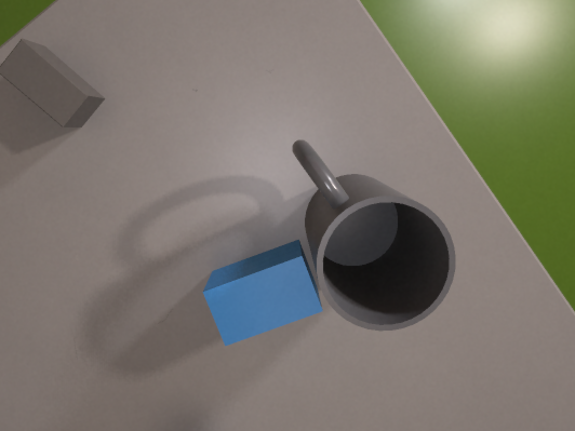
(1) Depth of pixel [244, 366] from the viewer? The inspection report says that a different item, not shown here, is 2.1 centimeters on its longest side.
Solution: 36.3 centimeters.
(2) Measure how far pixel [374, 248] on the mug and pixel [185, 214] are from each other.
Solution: 13 centimeters.
